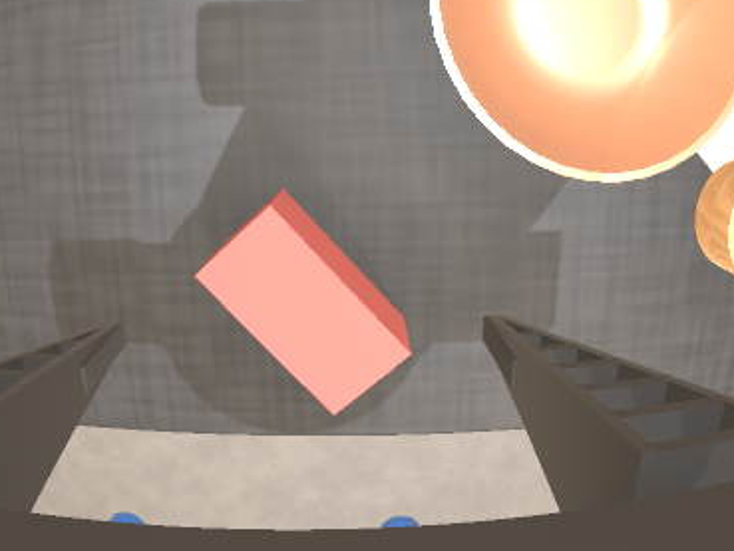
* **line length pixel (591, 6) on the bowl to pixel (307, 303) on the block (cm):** 15
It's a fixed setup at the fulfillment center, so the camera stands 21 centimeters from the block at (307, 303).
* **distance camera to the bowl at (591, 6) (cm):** 21.4
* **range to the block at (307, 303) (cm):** 21
